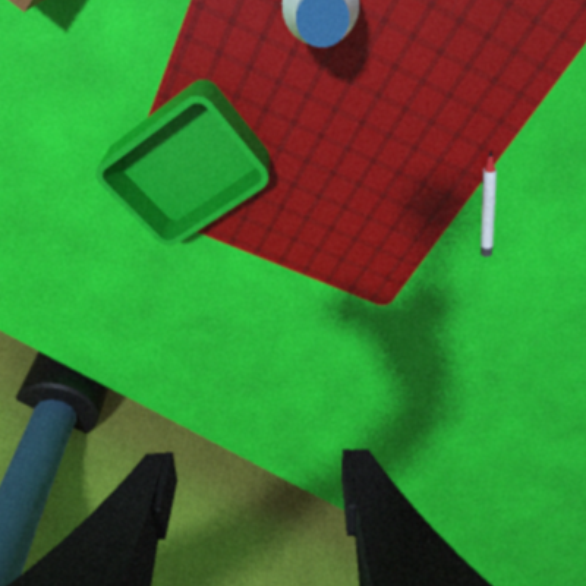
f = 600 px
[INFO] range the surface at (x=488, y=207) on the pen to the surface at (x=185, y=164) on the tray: 0.26 metres.
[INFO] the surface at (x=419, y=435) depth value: 0.714 metres.
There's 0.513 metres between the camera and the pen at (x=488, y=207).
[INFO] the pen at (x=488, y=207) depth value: 0.513 metres.
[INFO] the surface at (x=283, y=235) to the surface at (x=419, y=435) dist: 0.319 metres.
